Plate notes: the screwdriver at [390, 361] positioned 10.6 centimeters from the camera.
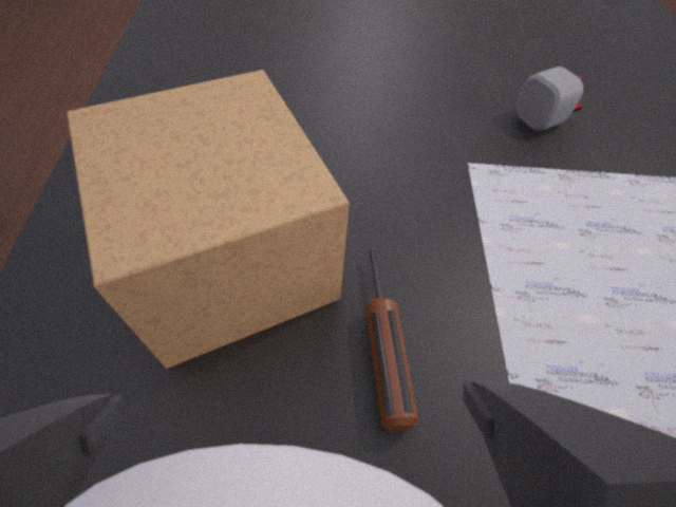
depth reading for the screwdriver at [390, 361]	10.6 centimeters
